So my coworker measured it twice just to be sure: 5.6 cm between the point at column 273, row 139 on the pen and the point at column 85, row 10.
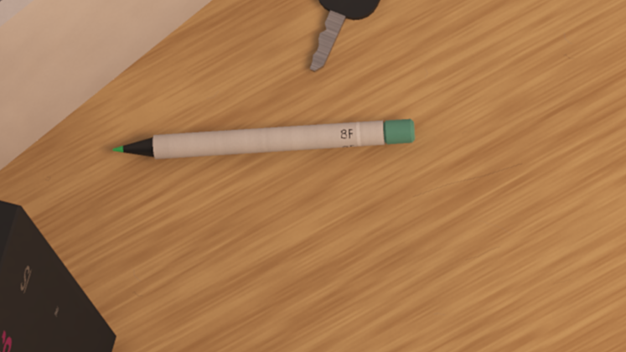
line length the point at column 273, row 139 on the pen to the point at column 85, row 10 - 5.6 cm
